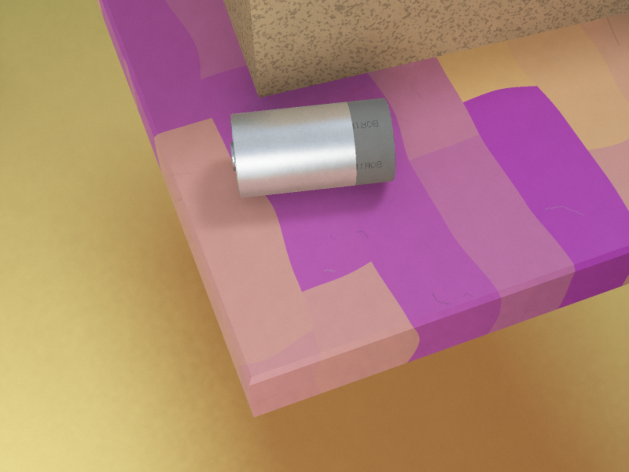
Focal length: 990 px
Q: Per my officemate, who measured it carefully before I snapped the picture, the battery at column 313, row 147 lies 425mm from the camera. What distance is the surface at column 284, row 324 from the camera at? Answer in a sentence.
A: The depth is 413mm.
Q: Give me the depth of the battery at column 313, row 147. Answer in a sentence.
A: The answer is 425mm.
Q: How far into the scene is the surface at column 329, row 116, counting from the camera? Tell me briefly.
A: 430mm.
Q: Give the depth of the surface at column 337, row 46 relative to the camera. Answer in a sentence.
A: The depth is 476mm.
